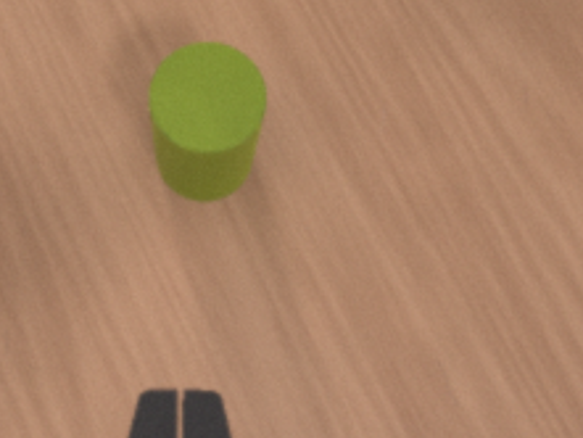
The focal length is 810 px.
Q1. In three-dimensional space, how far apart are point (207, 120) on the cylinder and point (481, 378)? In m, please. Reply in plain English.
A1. The segment joining point (207, 120) on the cylinder and point (481, 378) has a length of 0.115 metres.

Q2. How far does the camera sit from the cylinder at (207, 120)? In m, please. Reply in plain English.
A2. The cylinder at (207, 120) has a depth from the camera of 0.208 metres.

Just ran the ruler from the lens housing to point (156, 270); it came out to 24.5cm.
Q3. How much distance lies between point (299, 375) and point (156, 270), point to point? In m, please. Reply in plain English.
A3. Between point (299, 375) and point (156, 270), the distance is 0.054 metres.

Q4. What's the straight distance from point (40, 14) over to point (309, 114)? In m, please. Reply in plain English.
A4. From point (40, 14) to point (309, 114) it is 0.094 metres.

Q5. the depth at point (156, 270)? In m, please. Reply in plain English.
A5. The distance from the camera to point (156, 270) is 0.245 metres.

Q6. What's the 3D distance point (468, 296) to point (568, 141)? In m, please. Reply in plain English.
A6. Taking depth into account, point (468, 296) and point (568, 141) are 0.061 metres apart.

